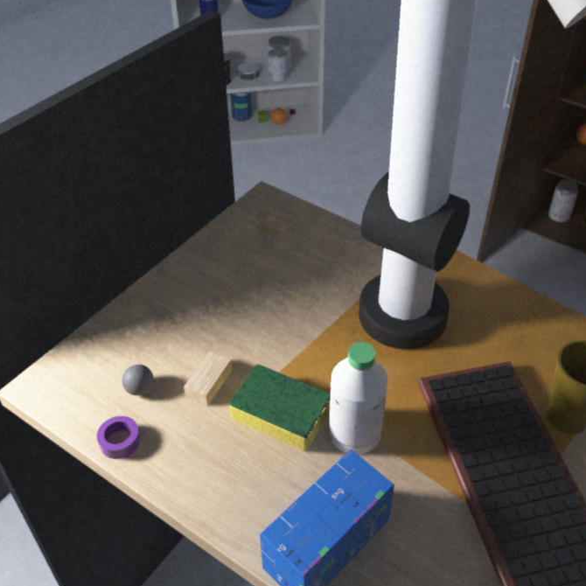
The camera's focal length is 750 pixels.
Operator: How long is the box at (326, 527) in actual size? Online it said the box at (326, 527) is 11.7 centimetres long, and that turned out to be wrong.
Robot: Maybe 15.4 centimetres.
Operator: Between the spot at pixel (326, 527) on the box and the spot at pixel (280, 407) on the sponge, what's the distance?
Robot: About 19 centimetres.
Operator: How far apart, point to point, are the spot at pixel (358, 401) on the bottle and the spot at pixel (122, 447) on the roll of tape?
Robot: It's about 28.8 centimetres.
